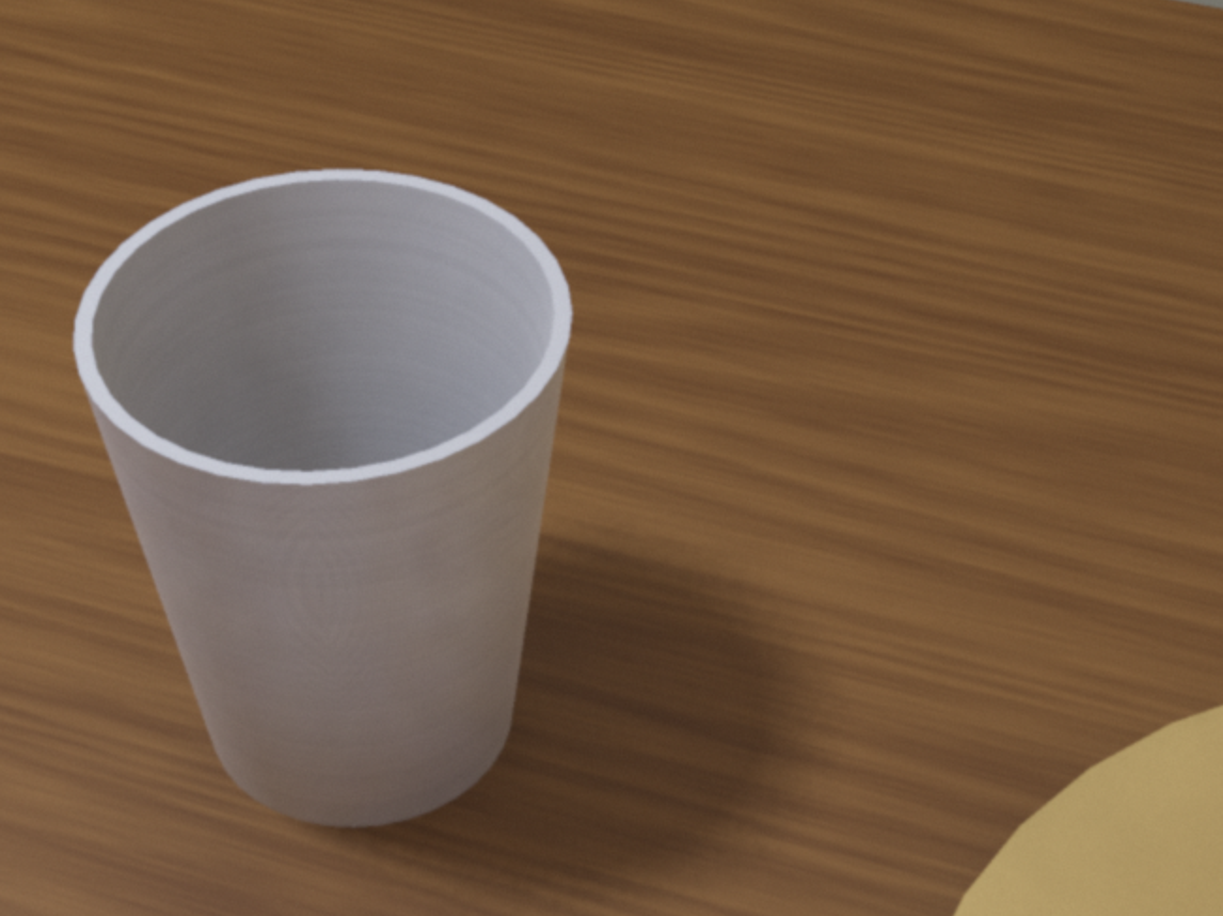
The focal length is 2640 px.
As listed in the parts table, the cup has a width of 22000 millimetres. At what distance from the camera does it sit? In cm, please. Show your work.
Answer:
22000 millimetres can't be right, so I'll go by the picture.
Real span ≈ 7.8 cm
Opposite edges: (149, 563), (555, 417)
Span in the image = √((555 − 149)² + (563 − 417)²) = 431 px
Depth = focal length × real span / span in the image = 2640 × 7.8 / 431 = 47.8 cm
